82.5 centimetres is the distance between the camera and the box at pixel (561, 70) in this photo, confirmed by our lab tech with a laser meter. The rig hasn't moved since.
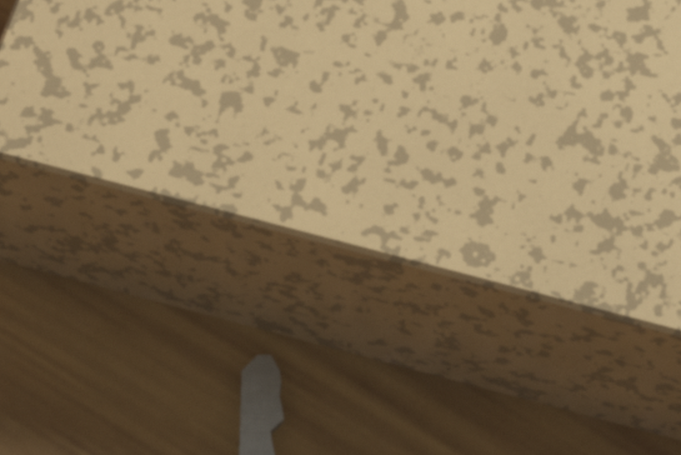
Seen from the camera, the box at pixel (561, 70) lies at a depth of 82.5 centimetres.
